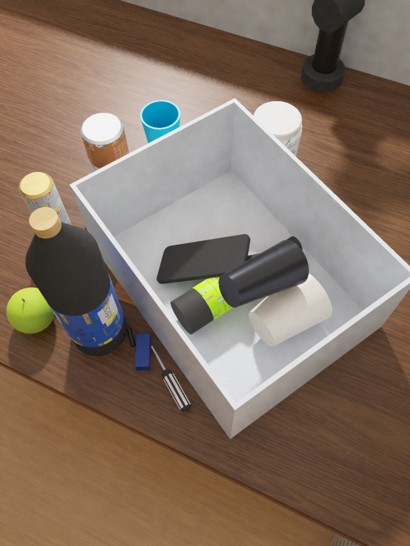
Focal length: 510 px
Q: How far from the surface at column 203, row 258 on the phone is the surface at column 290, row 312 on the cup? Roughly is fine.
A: I'd say 0.17 m.
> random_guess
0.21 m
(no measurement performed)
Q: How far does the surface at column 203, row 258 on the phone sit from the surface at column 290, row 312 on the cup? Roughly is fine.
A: I get 0.17 m.
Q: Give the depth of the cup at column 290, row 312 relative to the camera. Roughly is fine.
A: That's 0.74 m.
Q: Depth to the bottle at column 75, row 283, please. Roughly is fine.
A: It's 0.59 m away.
